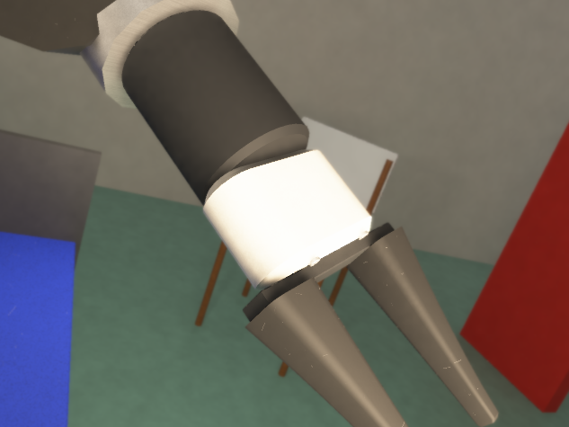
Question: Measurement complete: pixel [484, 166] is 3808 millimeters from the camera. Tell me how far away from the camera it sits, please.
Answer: 3808 millimeters

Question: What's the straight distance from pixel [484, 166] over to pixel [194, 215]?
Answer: About 2266 millimeters

